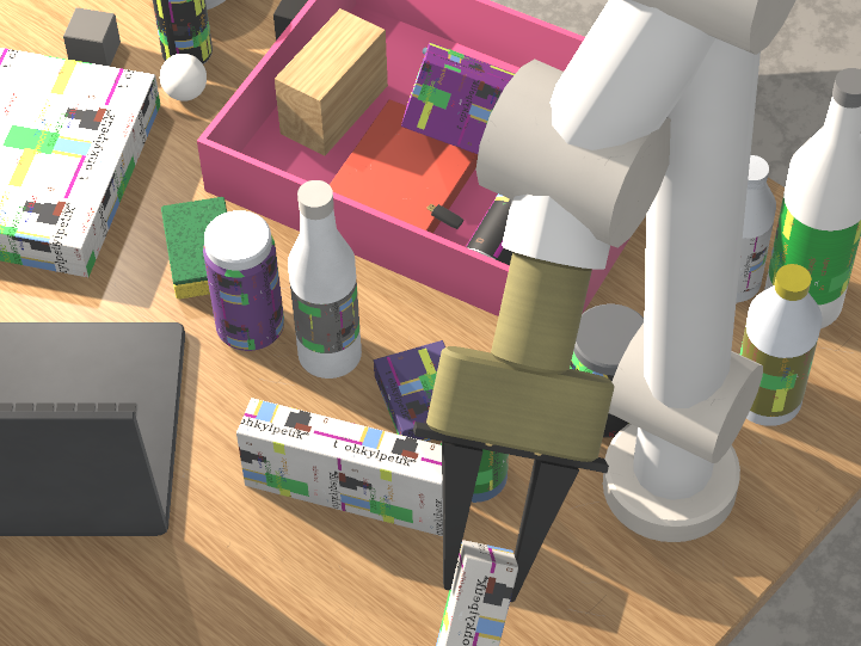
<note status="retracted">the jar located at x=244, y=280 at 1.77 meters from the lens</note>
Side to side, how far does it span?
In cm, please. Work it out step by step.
Depth ≈ 186.7 cm
Opposite edges: (210, 286), (278, 274)
Span in pixels = √((278 − 210)² + (286 − 274)²) = 69 px
Focal length ≈ 2060 px
True span = depth × span in pixels / focal length = 186.7 × 69 / 2060 = 6.3 cm
